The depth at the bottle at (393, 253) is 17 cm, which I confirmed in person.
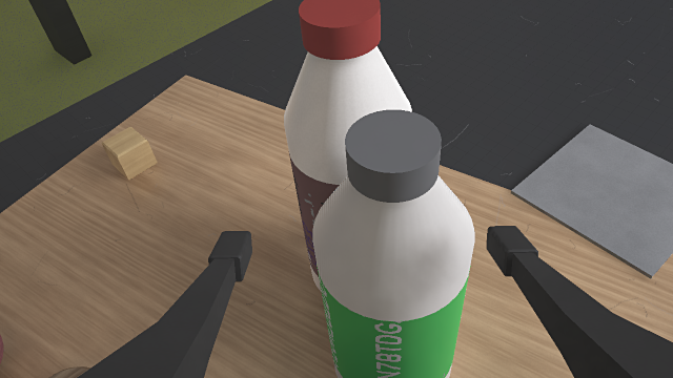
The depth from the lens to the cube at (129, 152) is 35.9 cm.
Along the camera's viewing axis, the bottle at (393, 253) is 17 cm out.
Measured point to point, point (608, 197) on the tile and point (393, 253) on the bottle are 21.4 cm apart.
